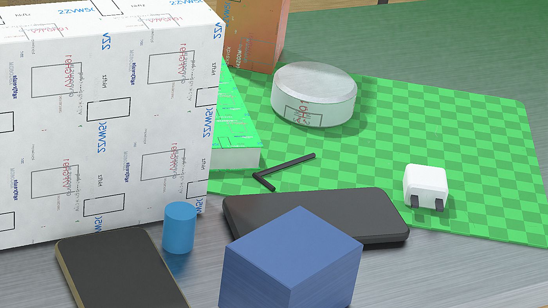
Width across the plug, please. Somewhere near 4 centimetres.
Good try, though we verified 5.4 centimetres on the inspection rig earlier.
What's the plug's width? It's 5.4 centimetres, as stated.
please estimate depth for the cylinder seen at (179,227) The camera is 104.9 centimetres from the cylinder seen at (179,227).
